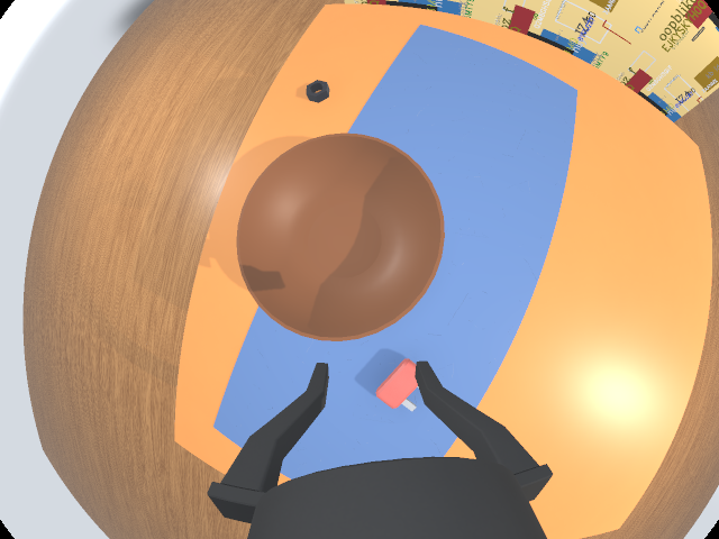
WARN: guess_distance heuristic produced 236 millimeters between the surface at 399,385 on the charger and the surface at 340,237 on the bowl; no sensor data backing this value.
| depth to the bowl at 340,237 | 261 millimeters |
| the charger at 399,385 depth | 226 millimeters |
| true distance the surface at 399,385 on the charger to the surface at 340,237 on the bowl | 149 millimeters |
